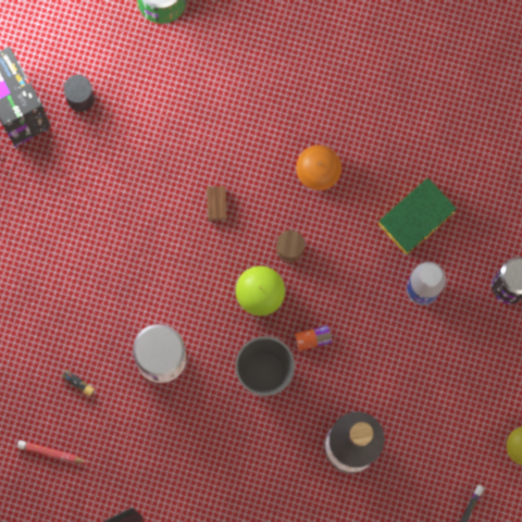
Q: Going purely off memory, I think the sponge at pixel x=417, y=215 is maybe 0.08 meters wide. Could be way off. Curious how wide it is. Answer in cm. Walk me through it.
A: Depth ≈ 351.4 cm
Edge pixels: (402, 199), (431, 231)
Apparent span = √((431 − 402)² + (231 − 199)²) = 43 px
Focal length ≈ 2400 px
Actual span = depth × apparent span / focal length = 351.4 × 43 / 2400 = 6.3 cm
